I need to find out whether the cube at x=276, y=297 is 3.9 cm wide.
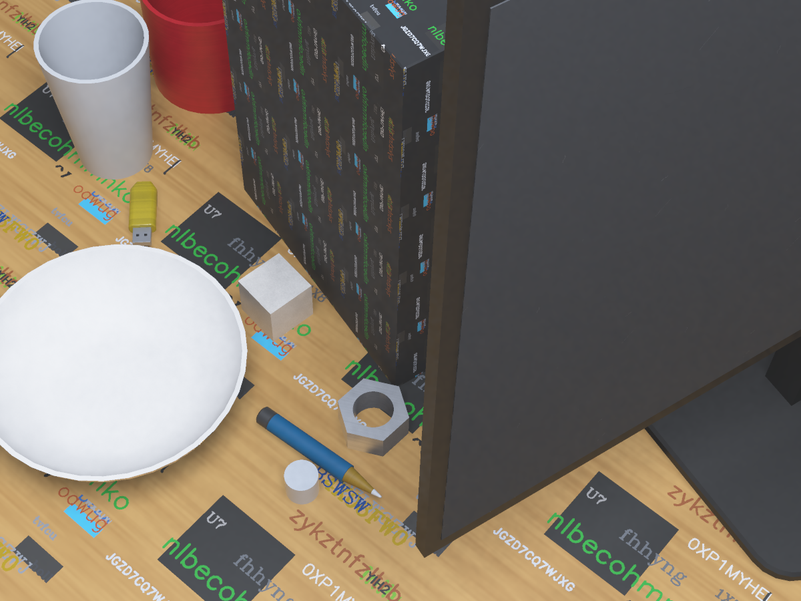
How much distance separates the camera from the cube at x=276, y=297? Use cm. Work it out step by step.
True span ≈ 4.4 cm
Edge pixels: (249, 315), (303, 277)
Apparent span = √((303 − 249)² + (315 − 277)²) = 66 px
Focal length ≈ 1510 px
Distance from the camera = focal length × true span / apparent span = 1510 × 4.4 / 66 = 100.7 cm
